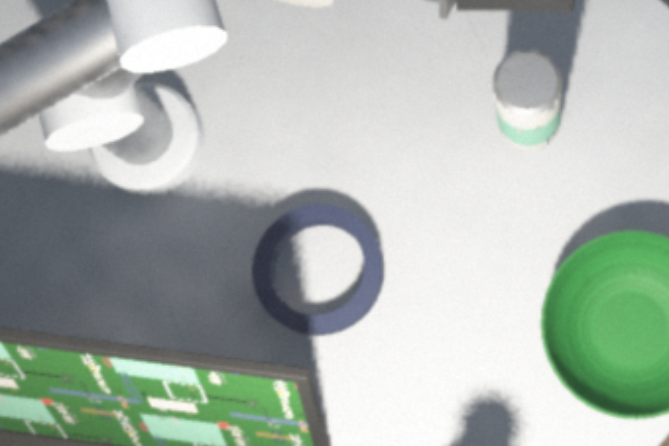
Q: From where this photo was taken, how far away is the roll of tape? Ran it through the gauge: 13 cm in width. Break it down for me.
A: Actual span ~ 13.0 cm (from the question)
Endpoints: (272, 316), (363, 225)
Span in the image = sqrt((363 - 272)**2 + (316 - 225)**2) = 129 px
Focal length ~ 1490 px
Distance from the camera = focal length * actual span / span in the image = 1490 * 13.0 / 129 = 150.2 cm
